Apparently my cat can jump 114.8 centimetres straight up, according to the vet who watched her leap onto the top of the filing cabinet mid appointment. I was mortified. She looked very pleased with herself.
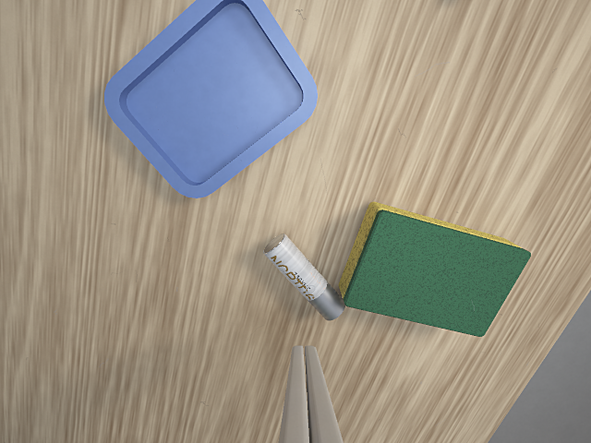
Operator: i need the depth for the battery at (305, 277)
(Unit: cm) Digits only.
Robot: 18.9
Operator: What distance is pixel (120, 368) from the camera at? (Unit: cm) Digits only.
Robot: 22.8
